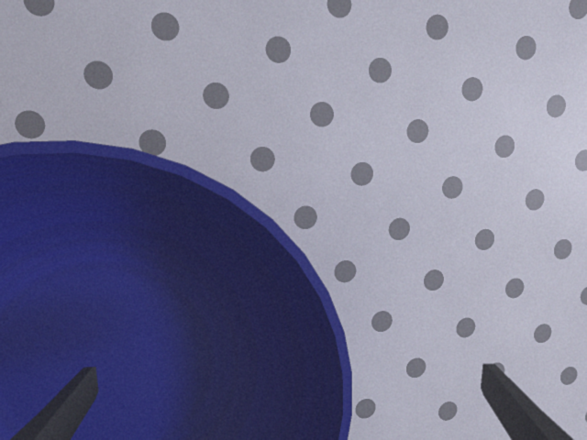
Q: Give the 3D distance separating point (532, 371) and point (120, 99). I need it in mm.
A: 200
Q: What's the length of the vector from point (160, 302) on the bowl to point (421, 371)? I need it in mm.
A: 109
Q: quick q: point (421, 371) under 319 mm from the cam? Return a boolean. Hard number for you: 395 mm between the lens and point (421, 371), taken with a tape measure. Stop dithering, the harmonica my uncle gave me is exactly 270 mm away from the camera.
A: false
